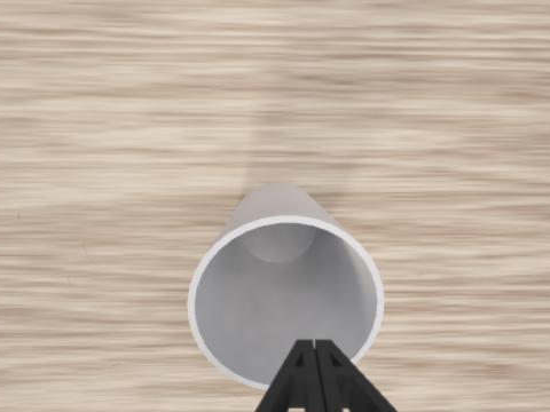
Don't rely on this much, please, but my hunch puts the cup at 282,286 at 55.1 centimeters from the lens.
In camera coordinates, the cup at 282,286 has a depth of 26.7 centimeters.
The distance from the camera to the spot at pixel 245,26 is 25.5 centimeters.
